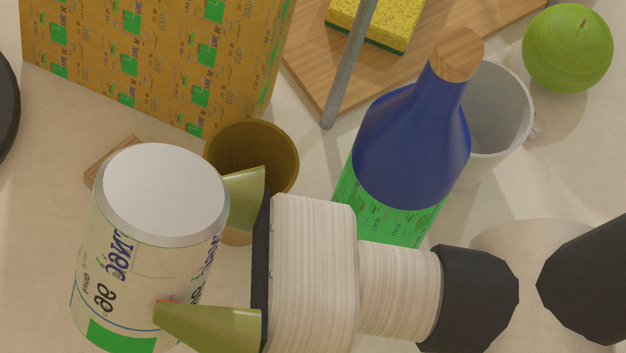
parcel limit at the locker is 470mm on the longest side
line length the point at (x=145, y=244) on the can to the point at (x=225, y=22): 276mm
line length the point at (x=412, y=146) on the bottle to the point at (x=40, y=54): 360mm
